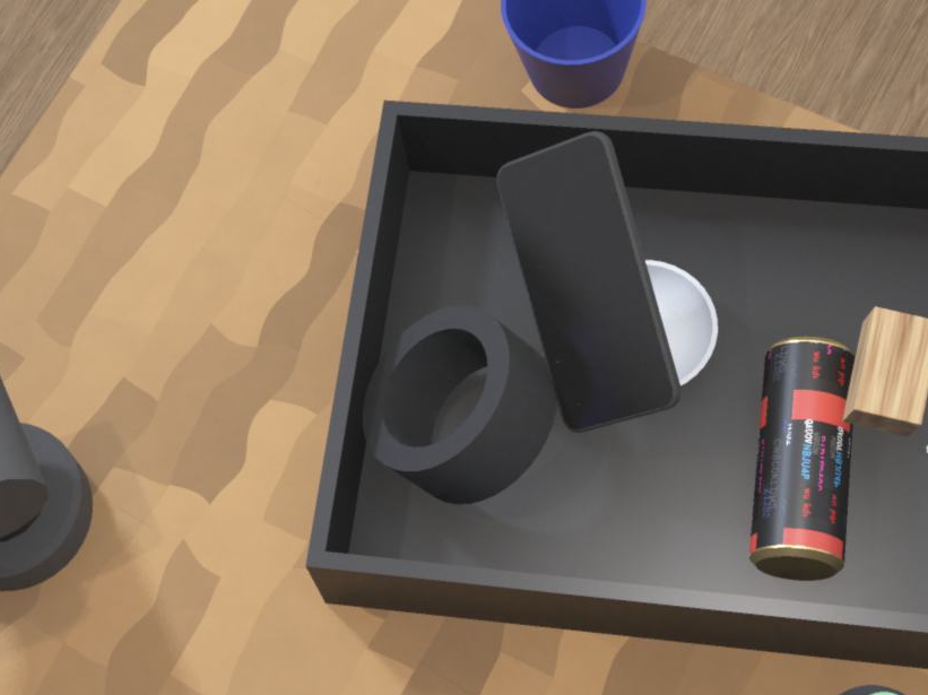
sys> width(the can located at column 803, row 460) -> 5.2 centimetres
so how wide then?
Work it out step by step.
Actual size ≈ 5.2 cm (your figure)
No estimate is needed, so the answer is 5.2 cm.
